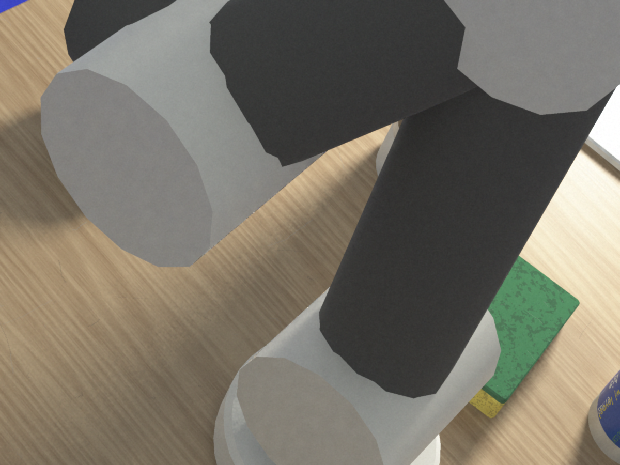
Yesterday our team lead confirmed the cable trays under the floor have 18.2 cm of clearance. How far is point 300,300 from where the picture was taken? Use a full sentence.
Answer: Seen from the camera, point 300,300 lies at a depth of 109 cm.
